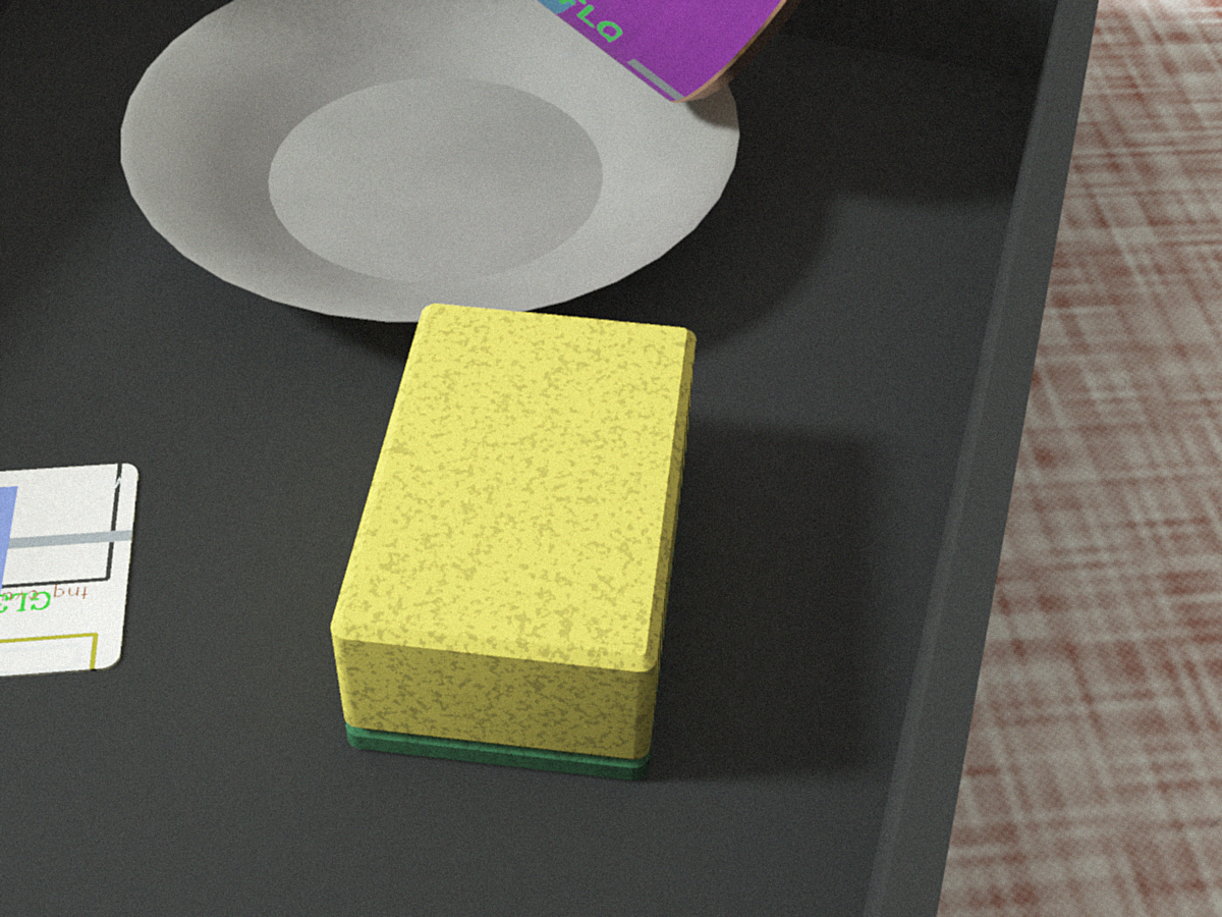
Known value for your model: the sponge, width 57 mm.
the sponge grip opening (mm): 57
